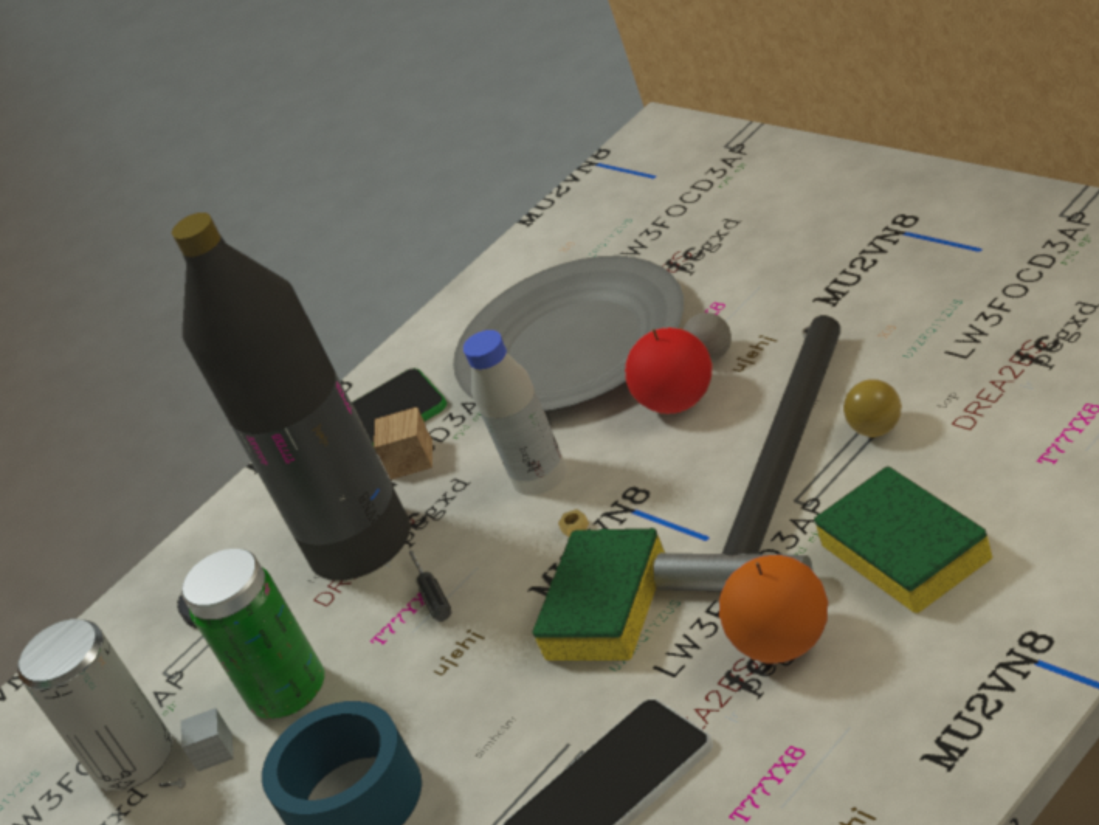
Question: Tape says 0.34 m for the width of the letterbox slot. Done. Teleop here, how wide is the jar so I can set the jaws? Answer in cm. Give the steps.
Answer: Depth ~ 144.0 cm
Opposite edges: (217, 656), (290, 610)
Size in pixels = sqrt((290 - 217)**2 + (656 - 610)**2) = 86 px
Focal length ~ 2020 px
True size = depth * size in pixels / focal length = 144.0 * 86 / 2020 = 6.1 cm
